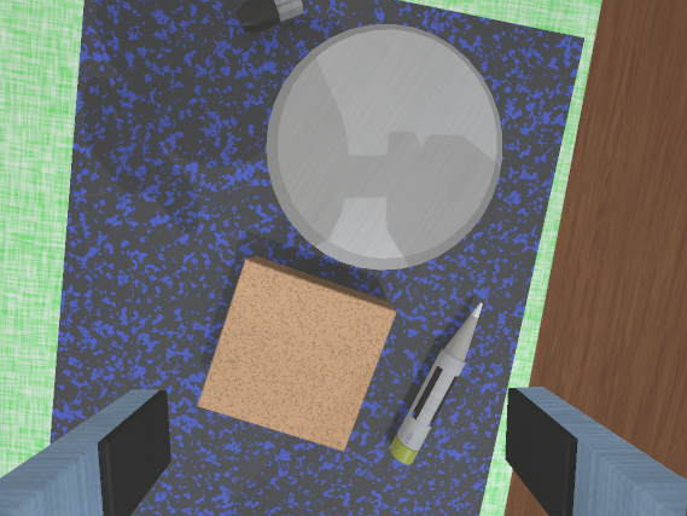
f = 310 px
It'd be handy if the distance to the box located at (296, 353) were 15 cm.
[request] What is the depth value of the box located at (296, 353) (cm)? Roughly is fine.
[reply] 18 cm
